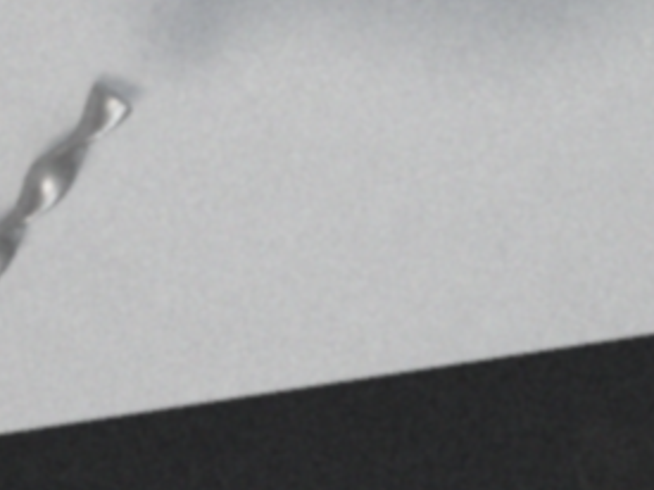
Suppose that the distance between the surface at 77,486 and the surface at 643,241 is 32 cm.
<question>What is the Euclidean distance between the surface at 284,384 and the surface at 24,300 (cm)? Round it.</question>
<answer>6 cm.</answer>
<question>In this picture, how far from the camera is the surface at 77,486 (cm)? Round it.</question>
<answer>51 cm.</answer>
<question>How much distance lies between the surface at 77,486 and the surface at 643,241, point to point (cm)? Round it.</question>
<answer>32 cm.</answer>
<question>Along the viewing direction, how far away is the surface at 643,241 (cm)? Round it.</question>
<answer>27 cm.</answer>
